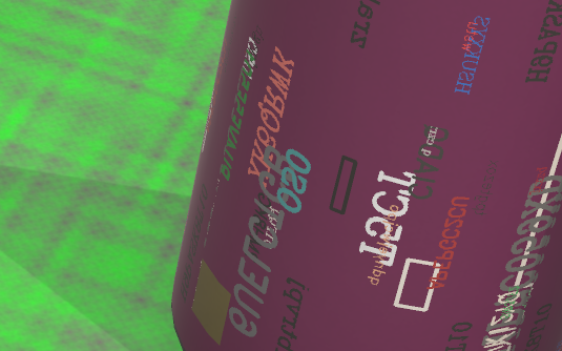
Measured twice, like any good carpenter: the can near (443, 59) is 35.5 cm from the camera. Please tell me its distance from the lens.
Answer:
That's given as 35.5 cm.
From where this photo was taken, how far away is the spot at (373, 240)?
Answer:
37.7 cm from the camera.
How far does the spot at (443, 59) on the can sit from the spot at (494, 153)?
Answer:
Straight line: 2 cm.
